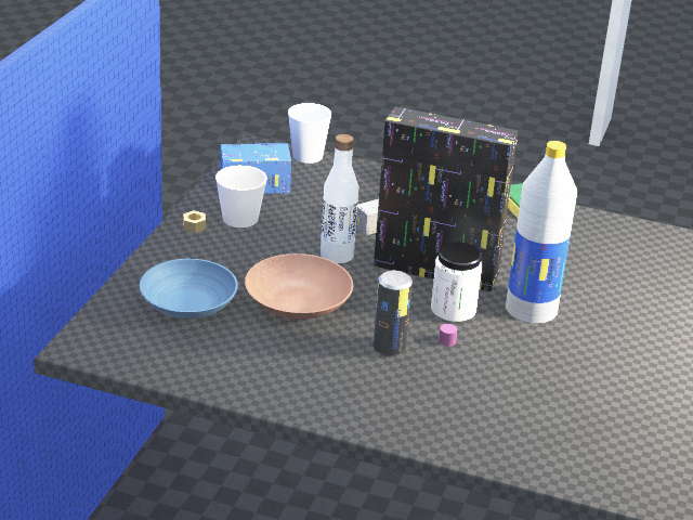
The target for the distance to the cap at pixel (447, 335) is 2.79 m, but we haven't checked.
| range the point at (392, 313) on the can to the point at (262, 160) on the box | 0.56 m. |
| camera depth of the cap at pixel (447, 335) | 2.29 m. |
